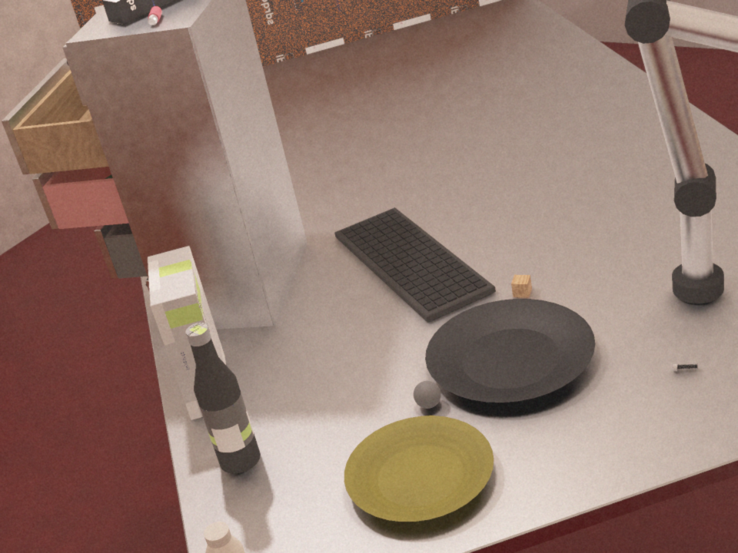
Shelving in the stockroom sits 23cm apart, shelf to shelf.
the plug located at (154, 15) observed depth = 158cm
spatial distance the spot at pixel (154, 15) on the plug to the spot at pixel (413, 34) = 137cm
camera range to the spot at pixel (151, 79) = 160cm
